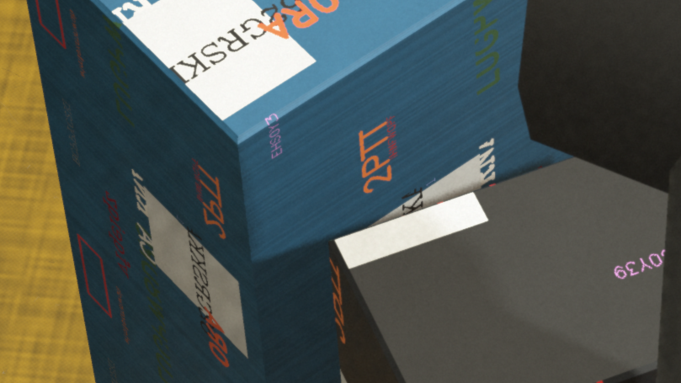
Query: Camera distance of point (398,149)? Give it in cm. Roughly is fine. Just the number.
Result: 64
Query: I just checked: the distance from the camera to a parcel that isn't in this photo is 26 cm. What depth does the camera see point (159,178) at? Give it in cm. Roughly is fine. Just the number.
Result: 64
